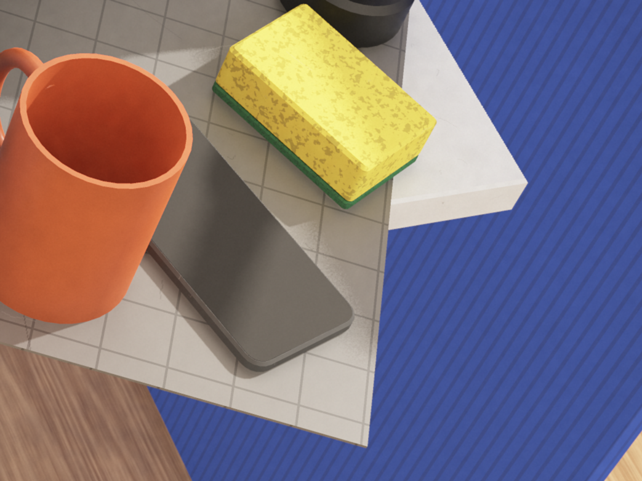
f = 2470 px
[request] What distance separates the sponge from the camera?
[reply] I'd say 4.4 feet.
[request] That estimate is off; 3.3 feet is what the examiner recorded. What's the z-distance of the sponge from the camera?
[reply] Using the given value, 3.3 feet.
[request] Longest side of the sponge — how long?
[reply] It's 0.3 feet long.
